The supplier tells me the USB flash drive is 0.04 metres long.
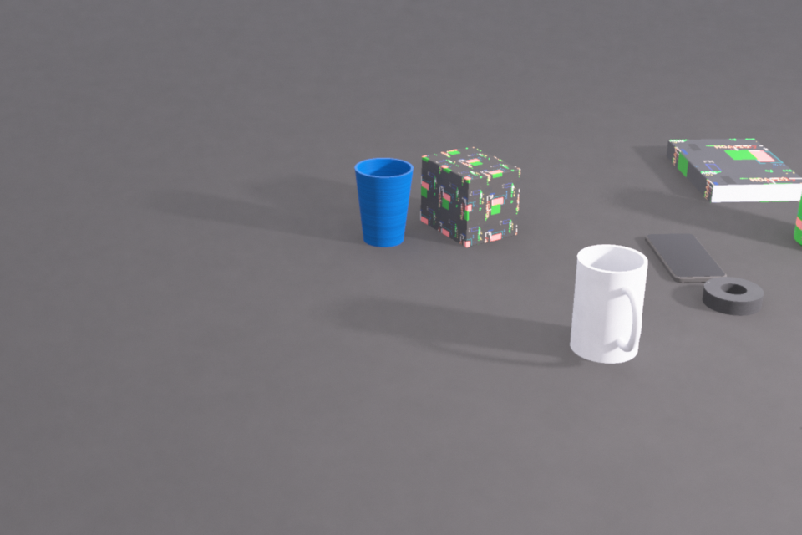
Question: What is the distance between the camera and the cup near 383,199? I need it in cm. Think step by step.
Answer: Real size ≈ 12.5 cm
Edge pixels: (384, 158), (384, 247)
Size in the image = 247 - 158 = 89 px
Focal length ≈ 1130 px
Depth = focal length * real size / size in the image = 1130 * 12.5 / 89 = 158.7 cm
